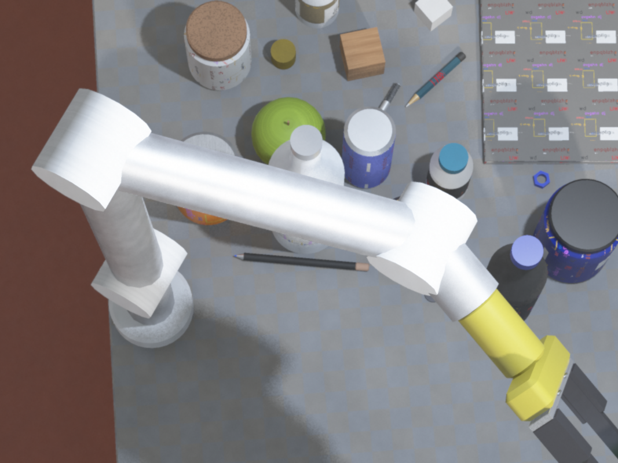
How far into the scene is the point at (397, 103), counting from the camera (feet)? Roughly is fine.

about 7 ft

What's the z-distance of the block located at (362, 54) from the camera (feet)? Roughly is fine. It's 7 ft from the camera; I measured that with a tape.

7 ft

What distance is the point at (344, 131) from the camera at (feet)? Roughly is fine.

about 7 ft

